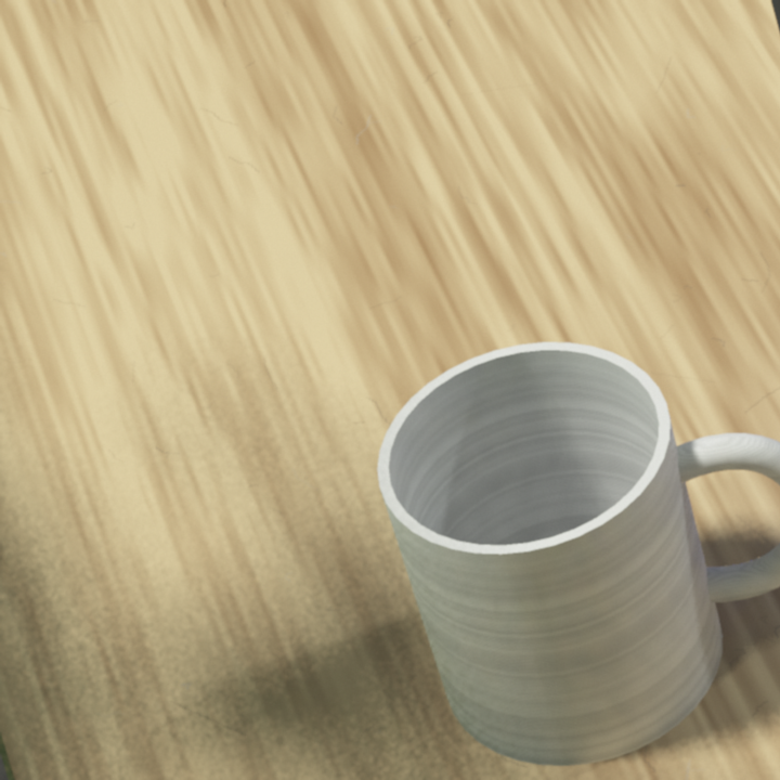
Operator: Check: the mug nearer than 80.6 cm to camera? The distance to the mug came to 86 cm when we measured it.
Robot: nope
